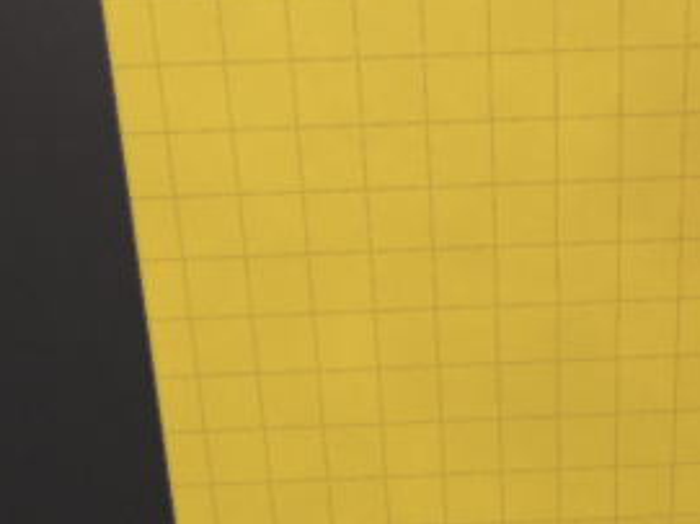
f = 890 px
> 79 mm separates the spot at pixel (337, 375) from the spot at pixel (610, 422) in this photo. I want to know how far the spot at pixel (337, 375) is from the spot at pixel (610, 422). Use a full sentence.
The vector from the spot at pixel (337, 375) to the spot at pixel (610, 422) has a length of 79 mm.
